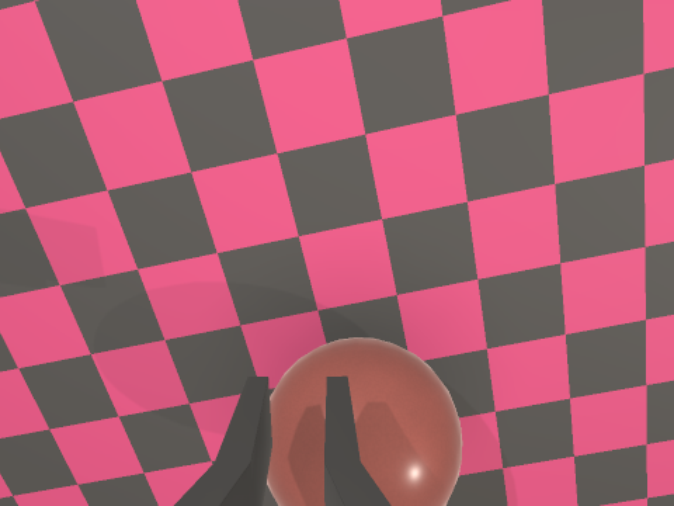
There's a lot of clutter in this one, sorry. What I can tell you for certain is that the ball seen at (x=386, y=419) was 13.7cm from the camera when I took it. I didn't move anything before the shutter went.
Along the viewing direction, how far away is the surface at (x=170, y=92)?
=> 15.6cm.
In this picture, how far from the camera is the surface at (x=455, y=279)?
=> 17.7cm.
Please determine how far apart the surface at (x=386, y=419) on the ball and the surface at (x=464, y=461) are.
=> 8.6cm.
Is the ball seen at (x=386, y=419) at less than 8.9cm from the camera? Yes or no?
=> No.
